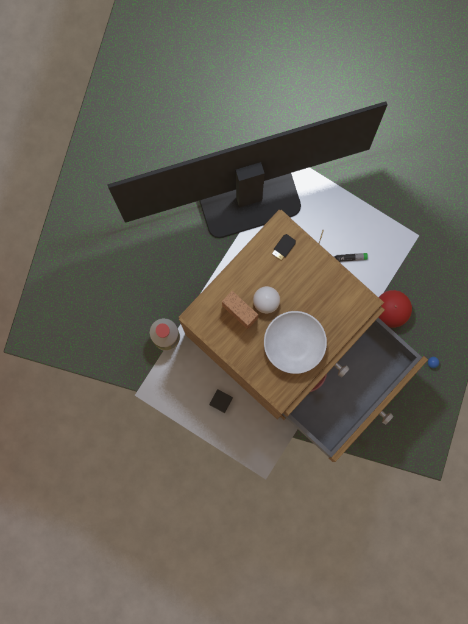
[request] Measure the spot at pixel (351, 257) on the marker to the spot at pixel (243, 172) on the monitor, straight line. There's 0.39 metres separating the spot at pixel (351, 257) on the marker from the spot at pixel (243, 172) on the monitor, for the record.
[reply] 0.39 metres.
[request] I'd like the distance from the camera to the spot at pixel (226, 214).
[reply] 2.91 metres.
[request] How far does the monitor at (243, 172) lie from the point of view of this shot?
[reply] 2.64 metres.
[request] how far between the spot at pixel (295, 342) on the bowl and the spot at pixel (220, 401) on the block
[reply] 0.34 metres.
